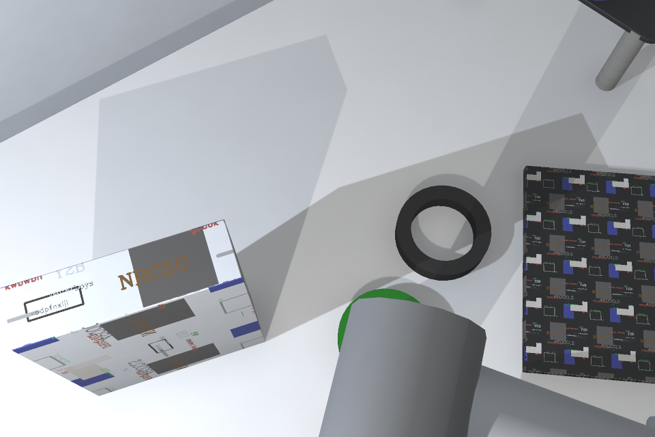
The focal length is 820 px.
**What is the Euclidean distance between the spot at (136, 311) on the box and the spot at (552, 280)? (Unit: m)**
0.495

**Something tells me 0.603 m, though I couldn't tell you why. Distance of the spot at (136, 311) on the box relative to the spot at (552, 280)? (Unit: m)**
0.495

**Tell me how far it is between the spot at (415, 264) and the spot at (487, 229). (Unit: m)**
0.095

